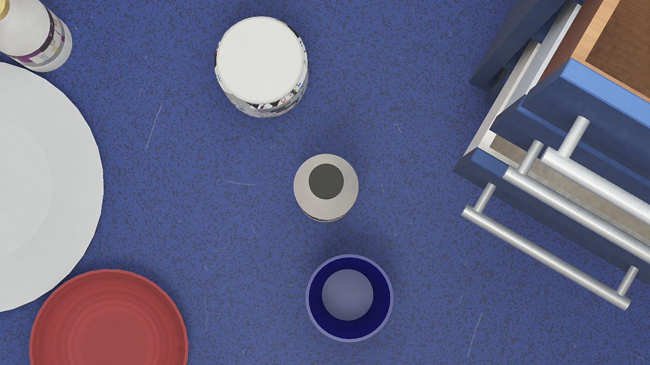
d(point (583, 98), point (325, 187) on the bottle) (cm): 43.8
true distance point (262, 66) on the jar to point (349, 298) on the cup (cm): 26.1
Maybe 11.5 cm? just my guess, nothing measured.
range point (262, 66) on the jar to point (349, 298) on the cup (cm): 26.1
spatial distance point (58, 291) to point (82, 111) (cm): 18.8
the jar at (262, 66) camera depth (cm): 128.7
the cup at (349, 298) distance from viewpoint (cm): 138.6
